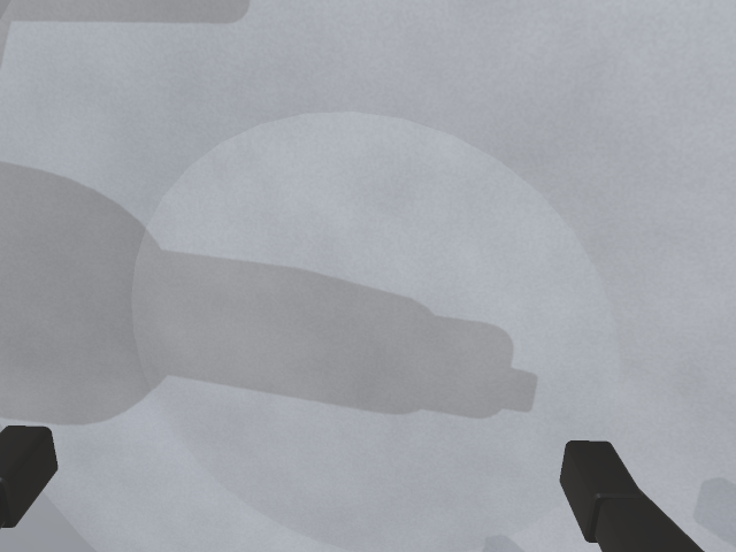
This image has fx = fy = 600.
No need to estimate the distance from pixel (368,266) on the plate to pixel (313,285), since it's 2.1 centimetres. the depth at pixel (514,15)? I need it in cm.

Approximately 14.5 centimetres

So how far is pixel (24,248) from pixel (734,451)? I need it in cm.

Approximately 23.8 centimetres

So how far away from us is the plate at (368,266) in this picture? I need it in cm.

Approximately 19.2 centimetres

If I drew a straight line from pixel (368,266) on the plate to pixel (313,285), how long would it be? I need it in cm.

2.1 centimetres

